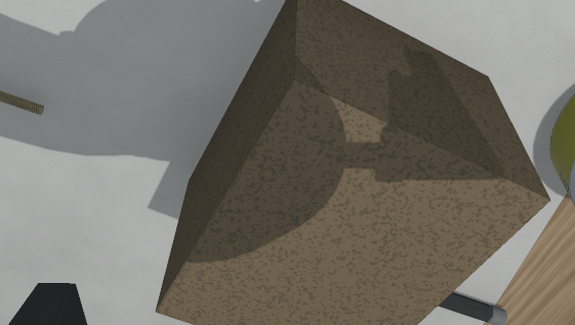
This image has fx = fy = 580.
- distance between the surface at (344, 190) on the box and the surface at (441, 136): 4cm
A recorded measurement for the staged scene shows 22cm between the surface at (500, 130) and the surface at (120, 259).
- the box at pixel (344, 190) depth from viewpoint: 19cm
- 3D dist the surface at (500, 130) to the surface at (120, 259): 22cm
